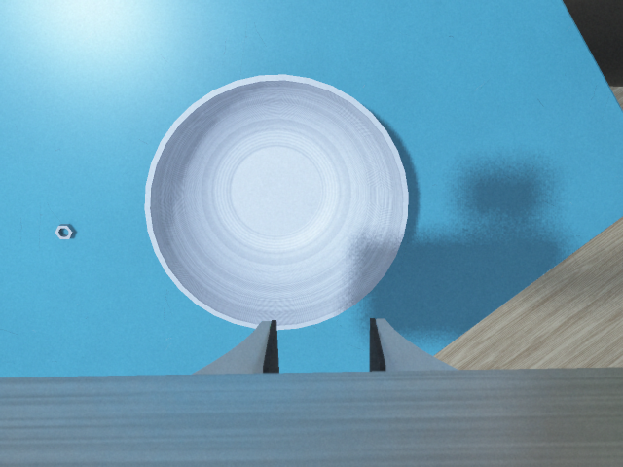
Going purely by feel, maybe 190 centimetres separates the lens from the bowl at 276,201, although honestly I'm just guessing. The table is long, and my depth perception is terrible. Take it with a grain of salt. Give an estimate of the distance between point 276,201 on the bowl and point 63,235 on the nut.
It's about 14.5 centimetres.
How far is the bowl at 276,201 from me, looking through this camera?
It's about 34.2 centimetres away.
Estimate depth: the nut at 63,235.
Depth: 33.5 centimetres.
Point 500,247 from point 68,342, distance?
About 32.6 centimetres.
